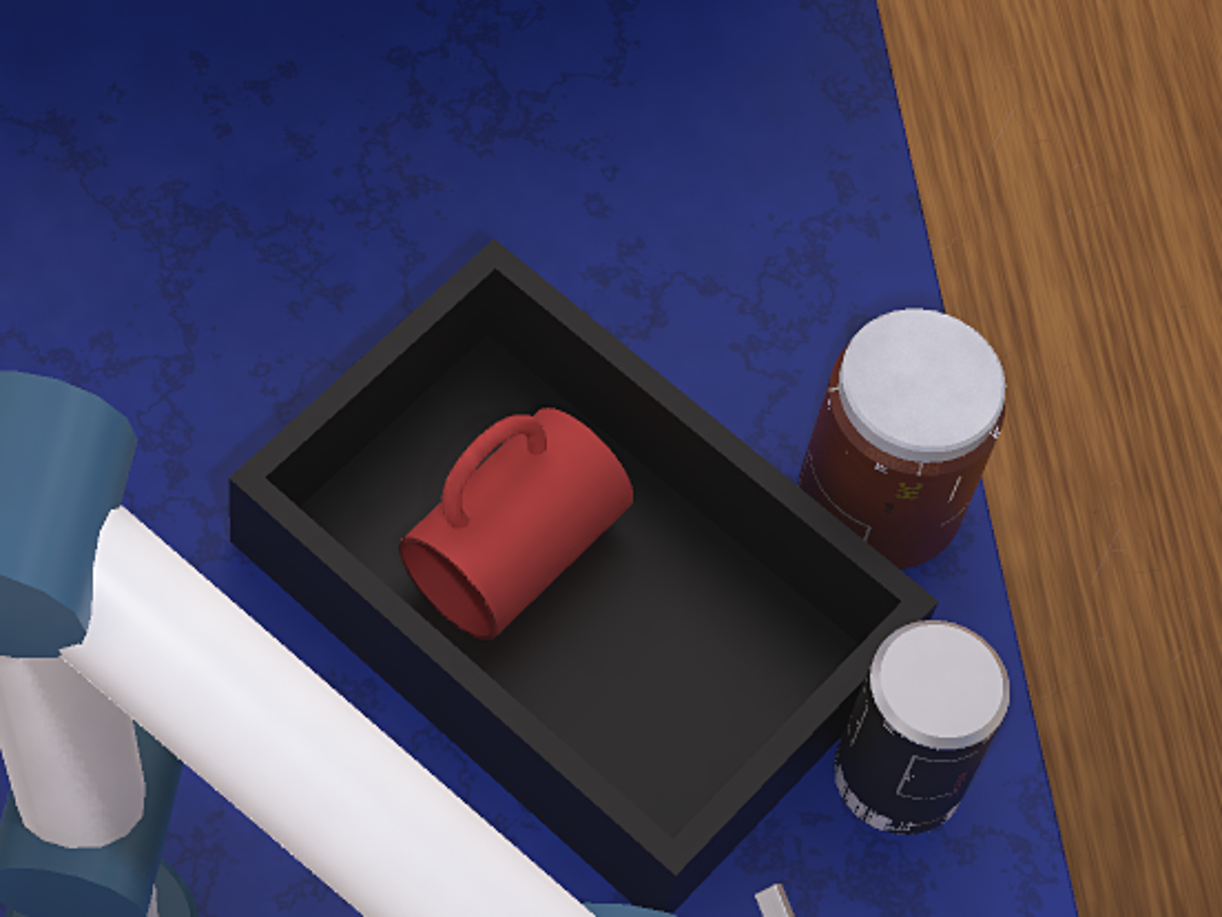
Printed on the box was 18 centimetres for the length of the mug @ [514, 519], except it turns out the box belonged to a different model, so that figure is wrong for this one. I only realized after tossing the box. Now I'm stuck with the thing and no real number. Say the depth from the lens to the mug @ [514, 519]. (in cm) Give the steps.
Actual size: about 12.5 cm
Edge pixels: (425, 597), (593, 434)
Apparent size = sqrt((593 - 425)^2 + (597 - 434)^2) = 234 px
Focal length: about 3180 px
Distance = focal length * actual size / apparent size = 3180 * 12.5 / 234 = 169.9 cm
